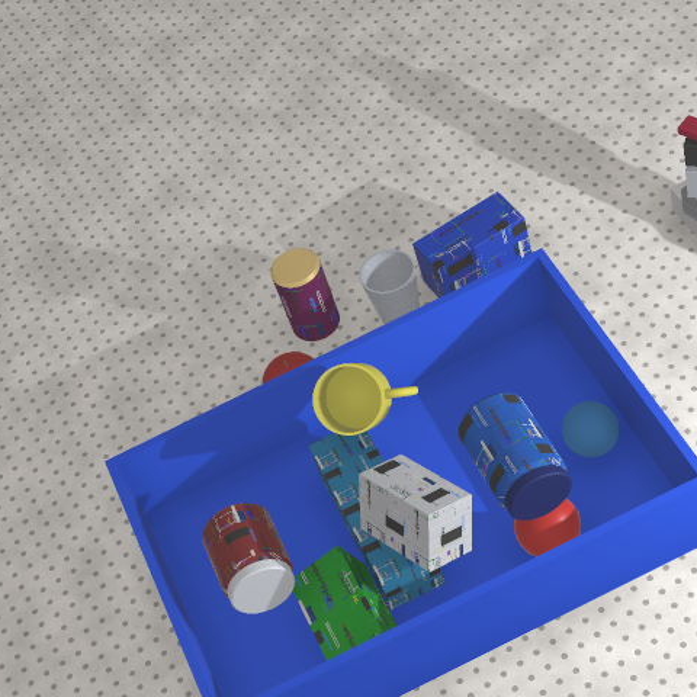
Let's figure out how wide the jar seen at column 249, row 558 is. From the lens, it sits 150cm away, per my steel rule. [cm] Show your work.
Depth ≈ 150.0 cm (given)
Endpoints: (215, 573), (281, 543)
Size in the image = √((281 − 215)² + (573 − 543)²) = 72 px
Focal length ≈ 1680 px
Real size = depth × size in the image / focal length = 150.0 × 72 / 1680 = 6.4 cm
